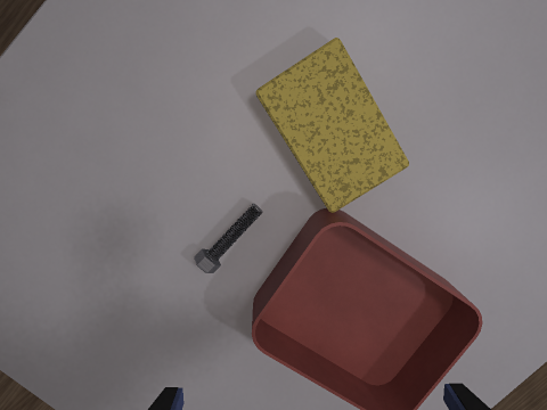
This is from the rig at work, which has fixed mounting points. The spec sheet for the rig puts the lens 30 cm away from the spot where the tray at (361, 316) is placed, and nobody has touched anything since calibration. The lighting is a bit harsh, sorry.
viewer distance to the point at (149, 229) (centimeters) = 28
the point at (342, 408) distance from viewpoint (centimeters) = 32
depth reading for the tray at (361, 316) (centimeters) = 30
